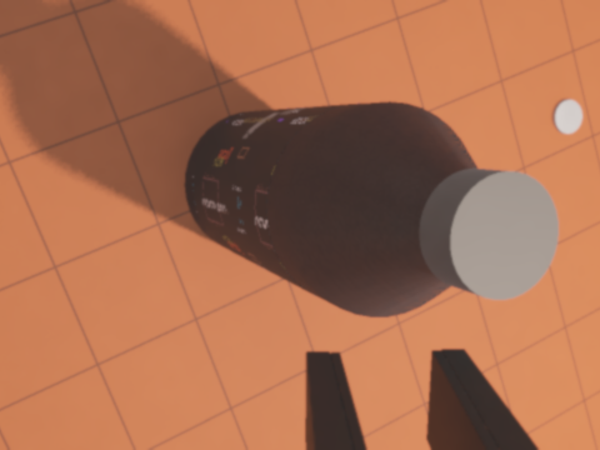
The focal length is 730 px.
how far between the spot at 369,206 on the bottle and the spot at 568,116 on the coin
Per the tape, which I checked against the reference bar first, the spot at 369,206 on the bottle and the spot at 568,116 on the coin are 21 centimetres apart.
21 centimetres
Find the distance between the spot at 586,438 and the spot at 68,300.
26.2 centimetres
